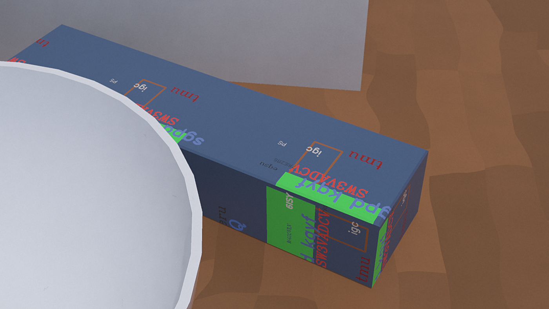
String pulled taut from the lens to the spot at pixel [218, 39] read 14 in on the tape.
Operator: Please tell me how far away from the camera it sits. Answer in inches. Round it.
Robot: 14 in
